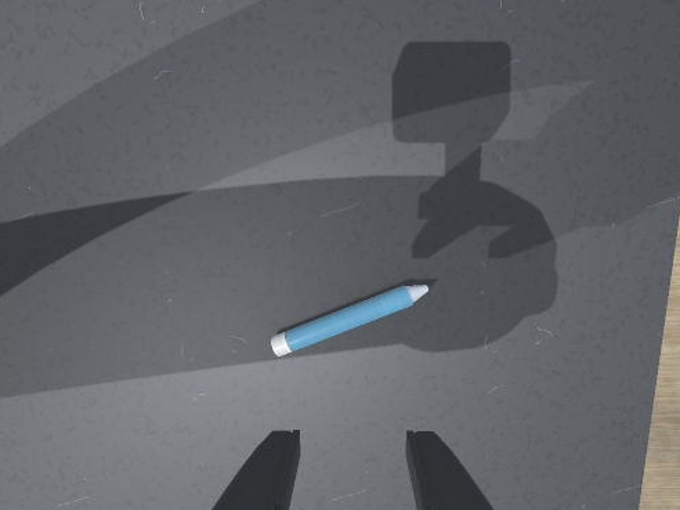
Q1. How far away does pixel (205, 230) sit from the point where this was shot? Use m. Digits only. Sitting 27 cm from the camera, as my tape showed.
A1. 0.27

